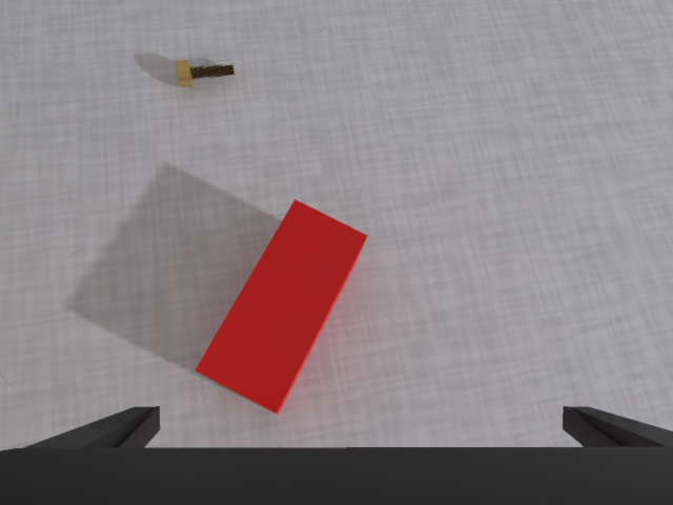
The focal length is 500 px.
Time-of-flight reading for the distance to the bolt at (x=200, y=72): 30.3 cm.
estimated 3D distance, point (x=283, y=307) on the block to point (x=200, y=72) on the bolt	16.2 cm
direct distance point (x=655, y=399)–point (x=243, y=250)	23.9 cm
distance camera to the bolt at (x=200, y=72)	30.3 cm
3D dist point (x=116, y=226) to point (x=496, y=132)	23.5 cm
